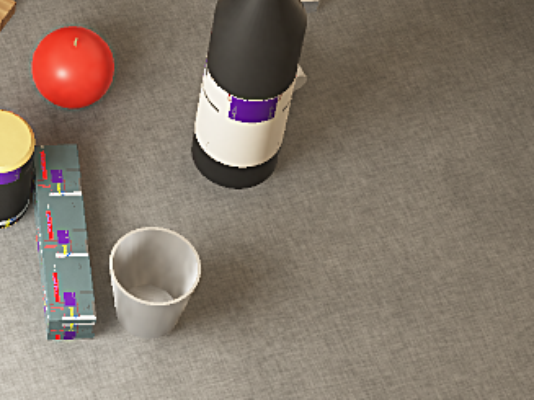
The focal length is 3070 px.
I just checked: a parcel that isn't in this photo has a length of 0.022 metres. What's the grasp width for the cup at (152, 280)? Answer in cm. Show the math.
Depth ≈ 296.5 cm
Edge pixels: (113, 282), (196, 282)
Span in pixels = 196 - 113 = 83 px
Physical span = depth × span in pixels / focal length = 296.5 × 83 / 3070 = 8.0 cm
